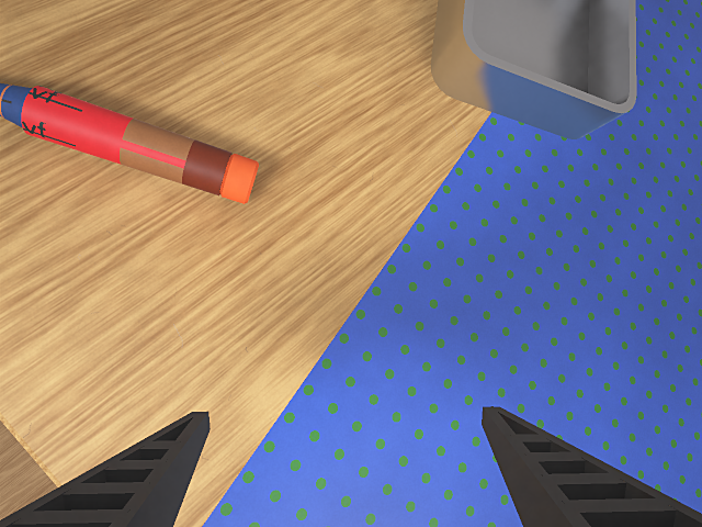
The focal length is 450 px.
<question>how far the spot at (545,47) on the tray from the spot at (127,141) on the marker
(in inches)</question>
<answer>approximately 8.3 in</answer>
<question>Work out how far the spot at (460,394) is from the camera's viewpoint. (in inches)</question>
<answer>approximately 7.4 in</answer>
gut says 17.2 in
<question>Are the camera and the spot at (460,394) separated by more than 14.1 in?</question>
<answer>no</answer>
